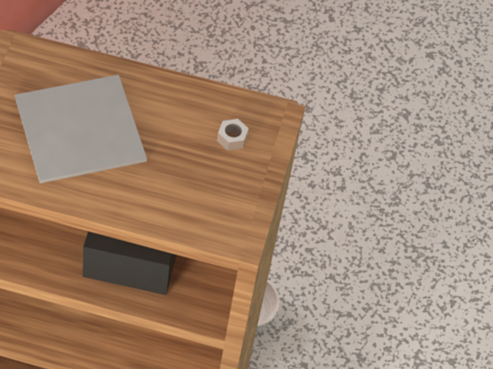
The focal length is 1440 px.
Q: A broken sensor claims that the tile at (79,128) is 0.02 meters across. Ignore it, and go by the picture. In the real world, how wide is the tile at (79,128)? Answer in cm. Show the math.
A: Distance: about 137.2 cm
Edges: (27, 139), (132, 117)
Span in pixels = sqrt((132 - 27)^2 + (139 - 117)^2) = 107 px
True span = distance * span in pixels / focal length = 137.2 * 107 / 1440 = 10.2 cm
